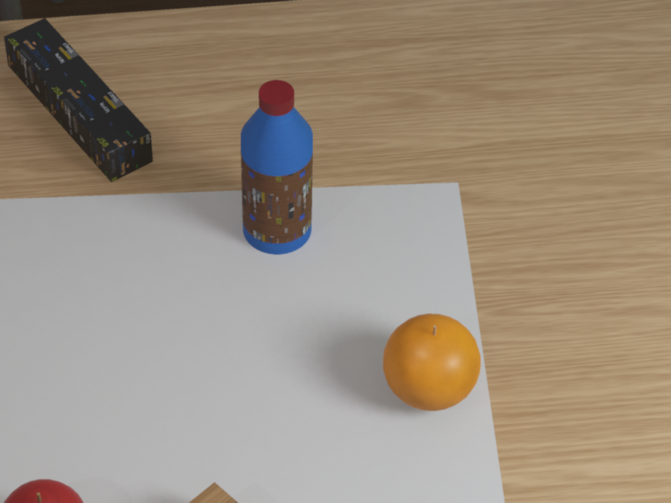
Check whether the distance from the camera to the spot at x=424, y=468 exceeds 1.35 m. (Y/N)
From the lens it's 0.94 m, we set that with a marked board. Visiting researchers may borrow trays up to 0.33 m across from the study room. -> N
